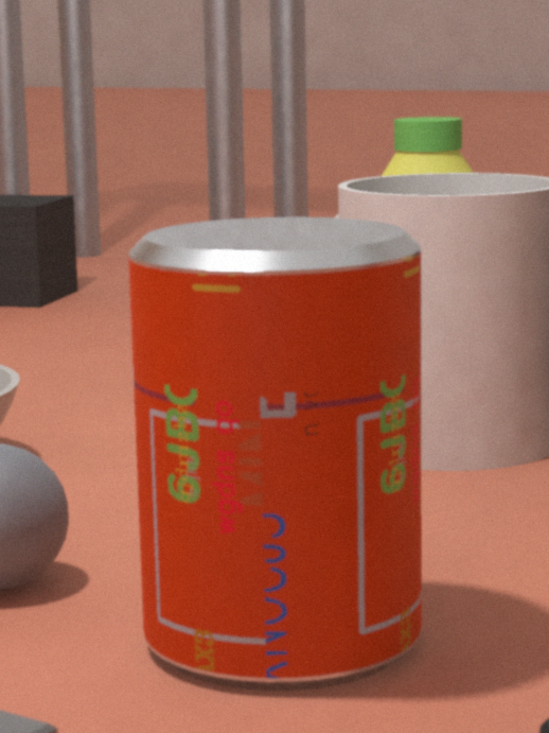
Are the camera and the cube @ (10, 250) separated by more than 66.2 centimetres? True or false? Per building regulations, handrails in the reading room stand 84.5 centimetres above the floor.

True

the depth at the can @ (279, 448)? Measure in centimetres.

39.7 centimetres

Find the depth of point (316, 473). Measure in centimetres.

39.9 centimetres

